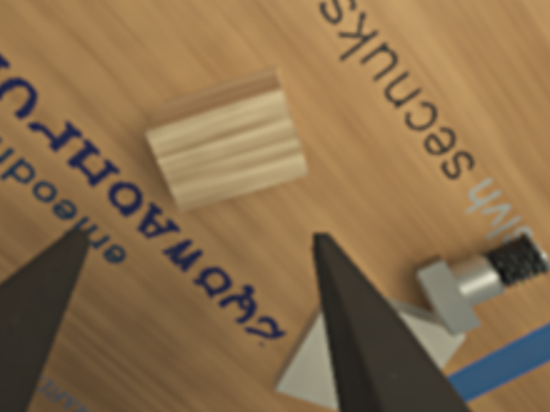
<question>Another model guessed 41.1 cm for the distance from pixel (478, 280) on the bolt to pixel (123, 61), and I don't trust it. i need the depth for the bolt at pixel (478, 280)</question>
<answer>Around 22.5 cm.</answer>
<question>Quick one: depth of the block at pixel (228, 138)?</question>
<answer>Around 17 cm.</answer>
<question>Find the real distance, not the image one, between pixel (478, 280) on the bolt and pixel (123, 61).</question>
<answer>Around 18.5 cm.</answer>
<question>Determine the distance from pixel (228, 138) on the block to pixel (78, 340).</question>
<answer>Around 16.7 cm.</answer>
